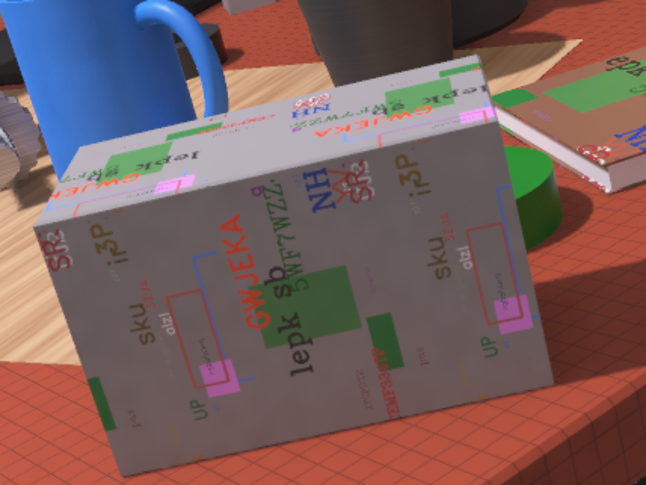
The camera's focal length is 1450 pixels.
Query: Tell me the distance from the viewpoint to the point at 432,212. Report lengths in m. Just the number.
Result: 0.379
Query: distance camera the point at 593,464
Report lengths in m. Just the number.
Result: 0.382
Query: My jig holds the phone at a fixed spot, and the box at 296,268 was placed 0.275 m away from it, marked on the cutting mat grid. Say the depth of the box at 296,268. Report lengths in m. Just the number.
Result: 0.275
